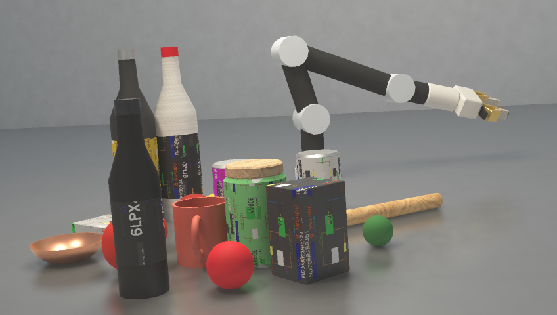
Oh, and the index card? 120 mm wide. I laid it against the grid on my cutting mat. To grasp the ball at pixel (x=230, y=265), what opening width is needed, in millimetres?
55
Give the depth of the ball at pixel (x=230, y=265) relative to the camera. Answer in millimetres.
824
